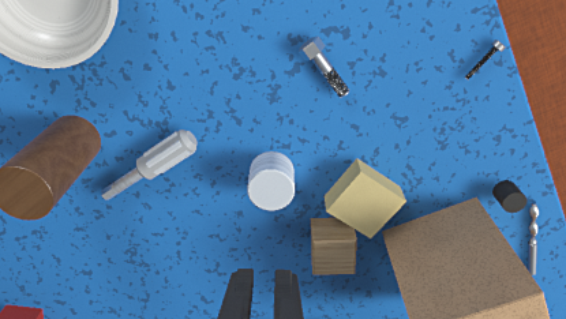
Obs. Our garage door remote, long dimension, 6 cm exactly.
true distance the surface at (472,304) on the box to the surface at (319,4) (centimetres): 19
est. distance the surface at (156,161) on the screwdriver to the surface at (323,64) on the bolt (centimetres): 12
